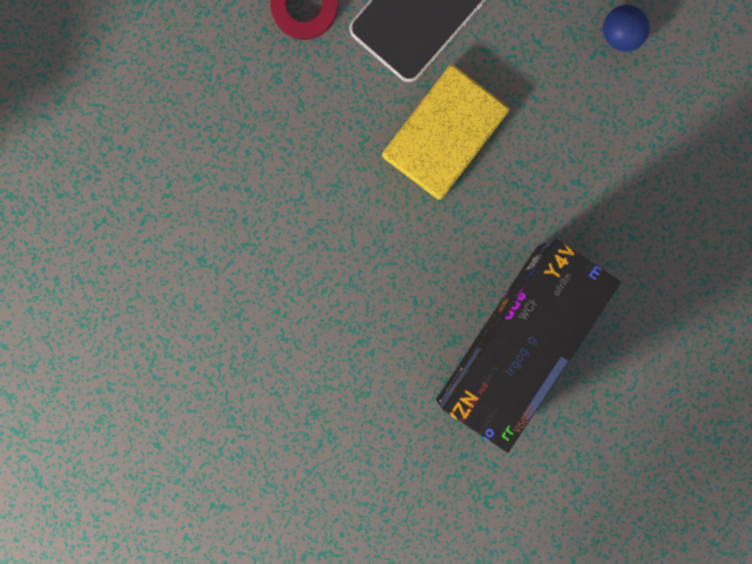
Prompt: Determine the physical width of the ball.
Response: 4 centimeters.

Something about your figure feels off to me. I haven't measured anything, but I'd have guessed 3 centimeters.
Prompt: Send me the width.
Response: 4 centimeters.

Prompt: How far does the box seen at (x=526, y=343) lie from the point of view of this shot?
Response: 151 centimeters.

